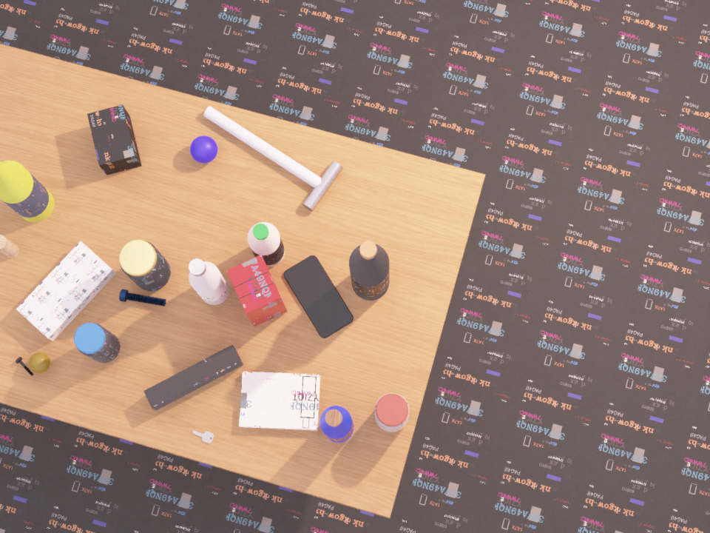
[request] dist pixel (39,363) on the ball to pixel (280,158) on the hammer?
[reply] 2.1 feet
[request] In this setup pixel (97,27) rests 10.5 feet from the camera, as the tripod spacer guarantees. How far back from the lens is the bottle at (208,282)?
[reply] 7.4 feet
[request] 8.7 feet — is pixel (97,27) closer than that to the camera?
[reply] nope
